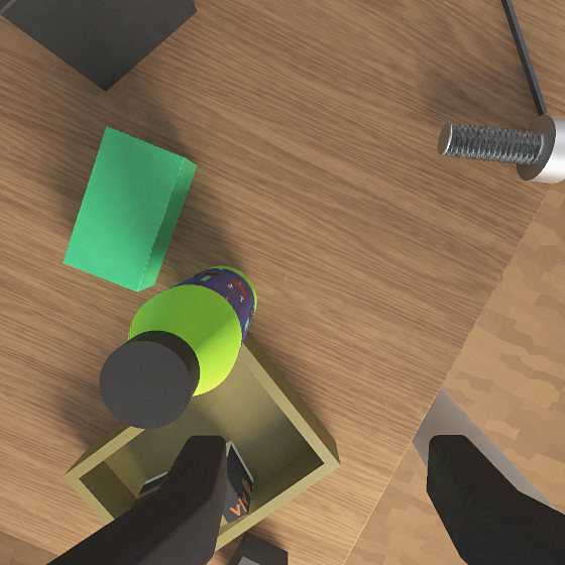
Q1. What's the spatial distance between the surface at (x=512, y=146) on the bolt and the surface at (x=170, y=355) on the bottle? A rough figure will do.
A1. 9 inches.

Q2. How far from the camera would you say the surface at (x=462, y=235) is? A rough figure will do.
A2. 11 inches.

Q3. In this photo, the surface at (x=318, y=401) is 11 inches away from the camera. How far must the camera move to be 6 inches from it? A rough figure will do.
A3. 5 inches.

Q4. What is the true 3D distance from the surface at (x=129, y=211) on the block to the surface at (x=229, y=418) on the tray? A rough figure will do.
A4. 6 inches.

